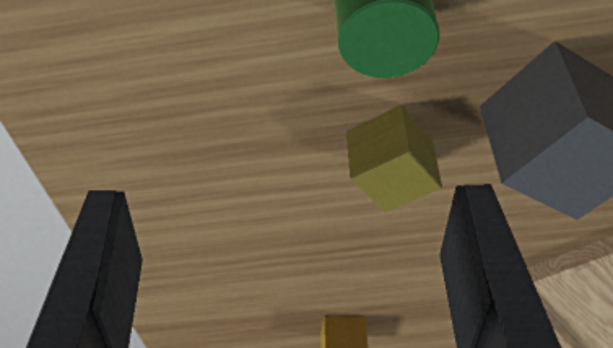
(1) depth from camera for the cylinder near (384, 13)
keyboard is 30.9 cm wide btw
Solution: about 27.3 cm
